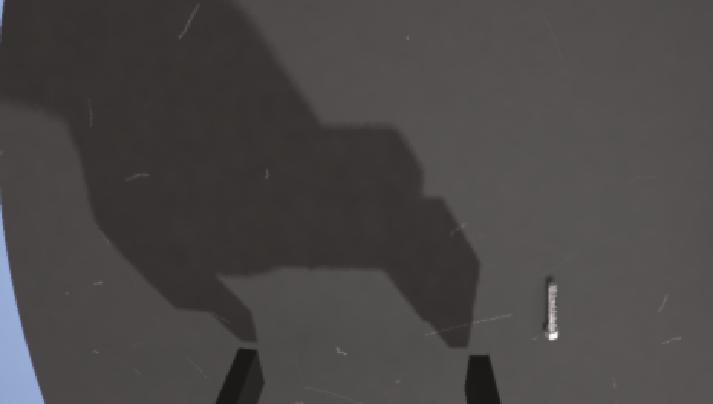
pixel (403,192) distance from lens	12.8 centimetres.
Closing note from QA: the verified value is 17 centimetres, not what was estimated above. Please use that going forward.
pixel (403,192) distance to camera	17 centimetres.
